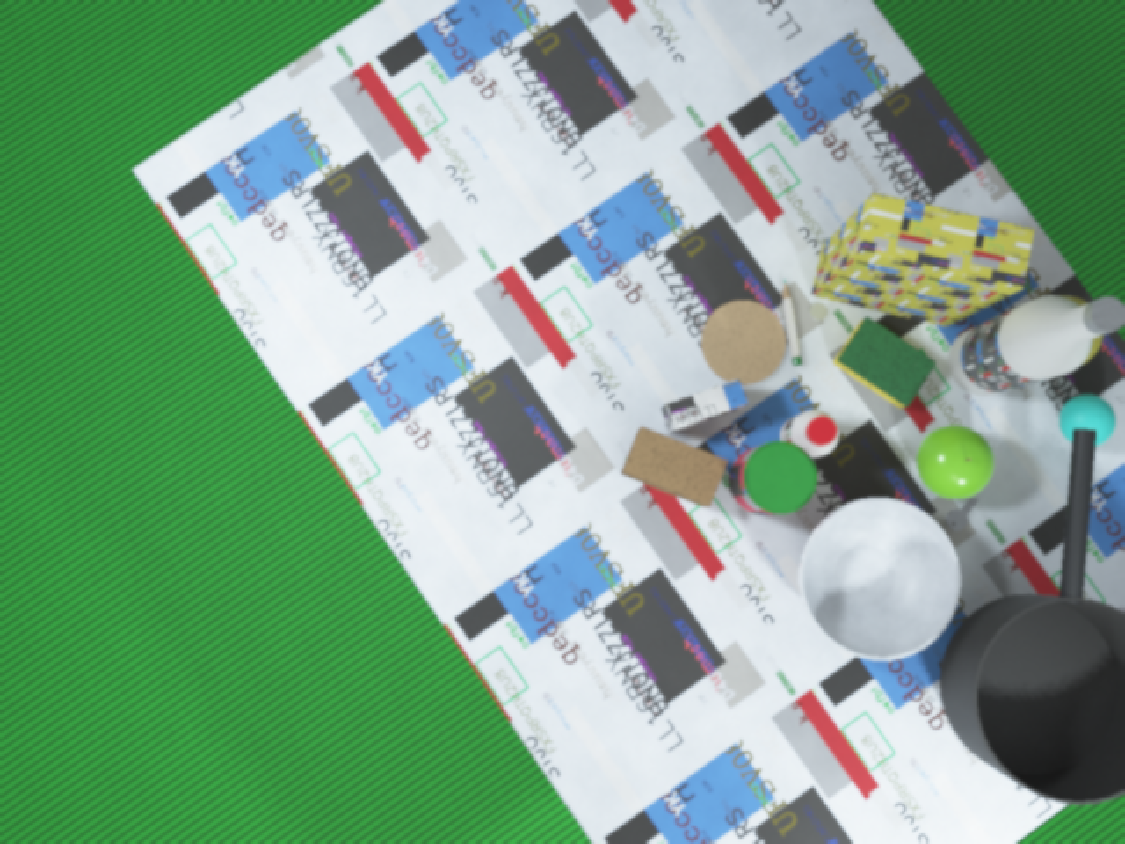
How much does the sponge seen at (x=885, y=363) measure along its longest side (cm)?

9

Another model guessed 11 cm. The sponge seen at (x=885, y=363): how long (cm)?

9

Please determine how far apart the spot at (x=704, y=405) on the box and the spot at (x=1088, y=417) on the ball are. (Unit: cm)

41

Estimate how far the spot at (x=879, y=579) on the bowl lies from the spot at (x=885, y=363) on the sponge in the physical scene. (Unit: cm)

23

